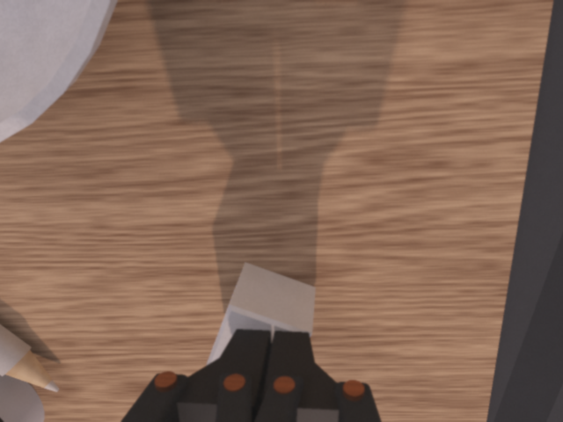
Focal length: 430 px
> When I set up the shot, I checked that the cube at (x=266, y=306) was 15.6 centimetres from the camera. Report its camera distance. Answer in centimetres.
That's 15.6 centimetres.
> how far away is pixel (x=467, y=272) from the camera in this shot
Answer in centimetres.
The depth is 16.8 centimetres.
